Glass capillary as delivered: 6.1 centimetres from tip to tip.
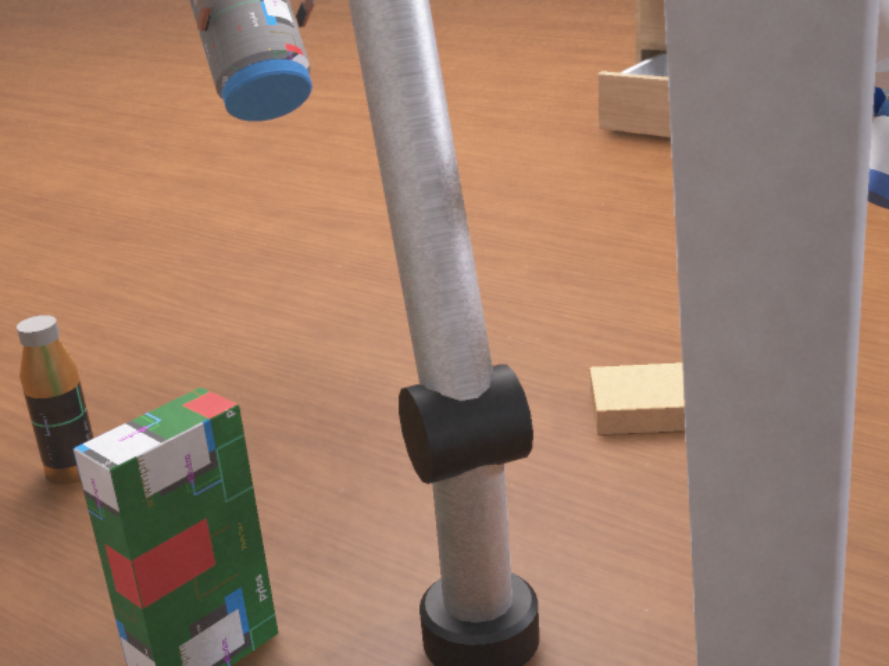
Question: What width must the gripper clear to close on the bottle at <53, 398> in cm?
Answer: Probably around 4.3 centimetres.

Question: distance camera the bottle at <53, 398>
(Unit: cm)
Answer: Maybe 93.1 centimetres.

